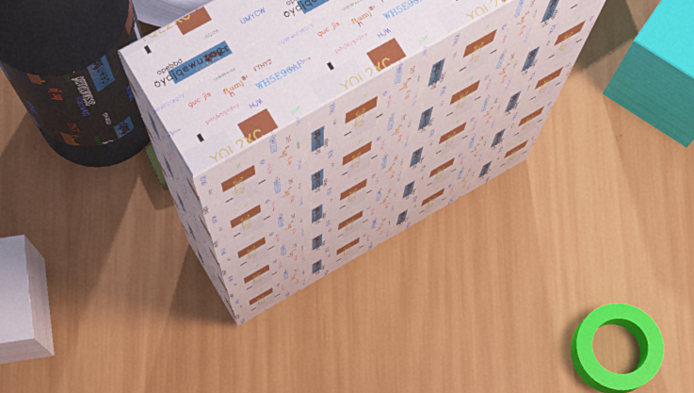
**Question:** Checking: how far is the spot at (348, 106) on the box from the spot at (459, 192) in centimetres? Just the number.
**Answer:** 27.8

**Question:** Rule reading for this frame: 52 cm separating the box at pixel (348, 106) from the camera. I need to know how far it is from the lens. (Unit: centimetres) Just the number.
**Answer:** 52

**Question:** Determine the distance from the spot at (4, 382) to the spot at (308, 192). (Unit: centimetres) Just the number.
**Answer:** 26.8

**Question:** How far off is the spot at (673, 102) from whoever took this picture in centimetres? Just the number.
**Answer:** 77.4

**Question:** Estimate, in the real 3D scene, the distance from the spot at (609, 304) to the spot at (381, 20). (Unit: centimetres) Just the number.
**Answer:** 31.9

